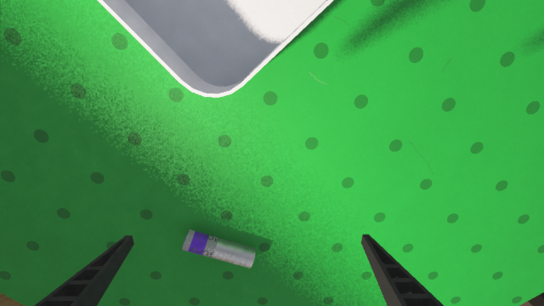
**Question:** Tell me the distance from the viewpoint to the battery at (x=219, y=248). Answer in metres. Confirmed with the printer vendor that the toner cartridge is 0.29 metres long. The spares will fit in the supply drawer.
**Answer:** ~0.232 metres

